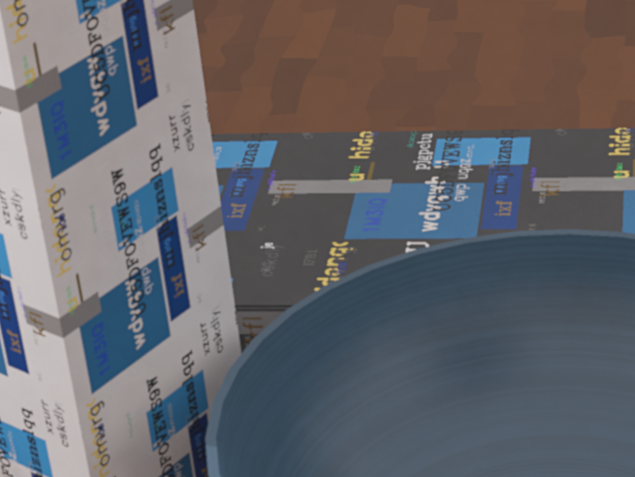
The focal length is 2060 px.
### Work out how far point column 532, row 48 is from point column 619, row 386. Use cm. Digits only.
29

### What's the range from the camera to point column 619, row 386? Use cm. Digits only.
65.9

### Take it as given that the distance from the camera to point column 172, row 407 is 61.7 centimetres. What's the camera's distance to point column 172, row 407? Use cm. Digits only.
61.7

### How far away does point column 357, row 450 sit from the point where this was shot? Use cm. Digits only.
64.5

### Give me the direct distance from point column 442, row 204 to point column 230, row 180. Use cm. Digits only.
8.6

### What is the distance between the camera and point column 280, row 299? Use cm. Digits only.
71.5

